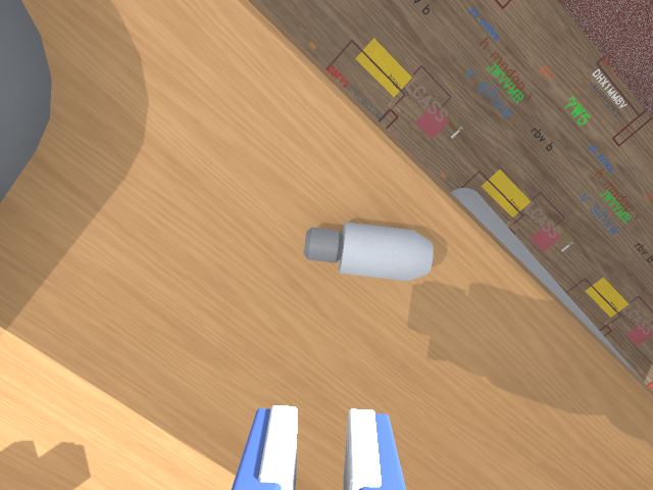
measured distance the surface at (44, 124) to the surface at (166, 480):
181 mm
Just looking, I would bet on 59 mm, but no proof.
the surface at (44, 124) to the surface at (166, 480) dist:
181 mm
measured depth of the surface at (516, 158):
1017 mm
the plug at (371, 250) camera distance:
171 mm
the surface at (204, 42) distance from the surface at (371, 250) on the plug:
91 mm
